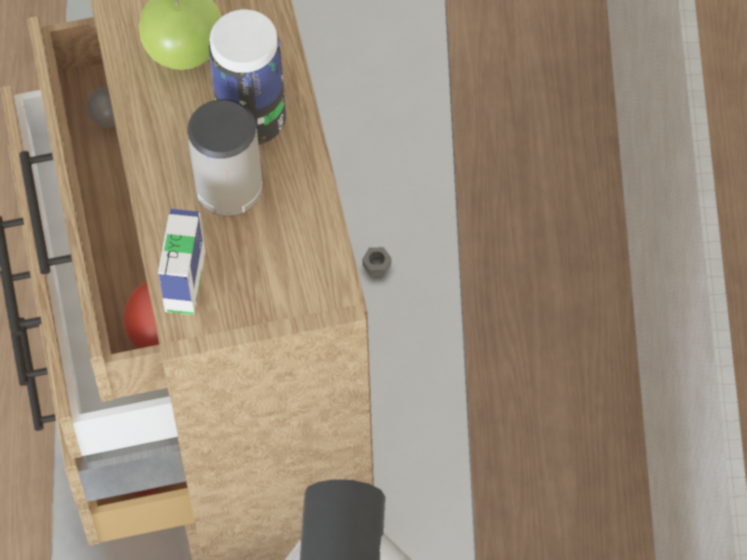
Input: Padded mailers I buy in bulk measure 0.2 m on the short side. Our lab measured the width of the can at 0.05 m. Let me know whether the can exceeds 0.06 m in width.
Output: No.
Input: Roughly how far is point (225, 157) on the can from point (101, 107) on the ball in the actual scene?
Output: 0.24 m.
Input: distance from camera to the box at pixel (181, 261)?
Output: 1.92 m.
